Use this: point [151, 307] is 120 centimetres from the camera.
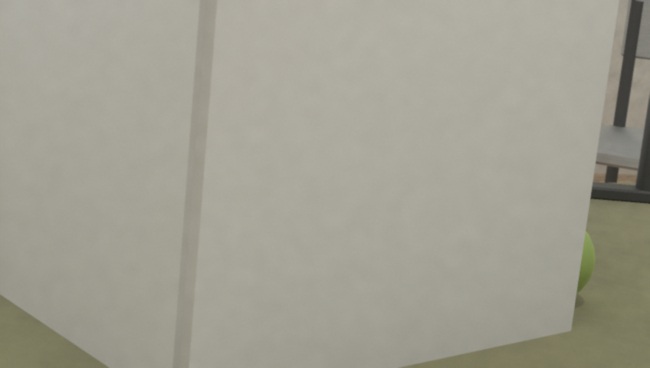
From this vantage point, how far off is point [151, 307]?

You said it's 120 centimetres.

